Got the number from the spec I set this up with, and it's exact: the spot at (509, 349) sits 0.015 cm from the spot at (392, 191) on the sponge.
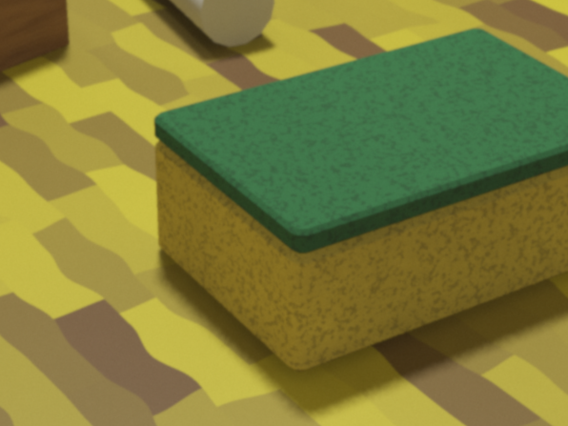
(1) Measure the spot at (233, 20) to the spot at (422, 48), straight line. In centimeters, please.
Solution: about 9.8 cm
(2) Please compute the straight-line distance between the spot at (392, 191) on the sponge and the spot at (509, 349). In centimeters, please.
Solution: Roughly 4.7 cm. The 0.015 cm figure must have the wrong number or unit.
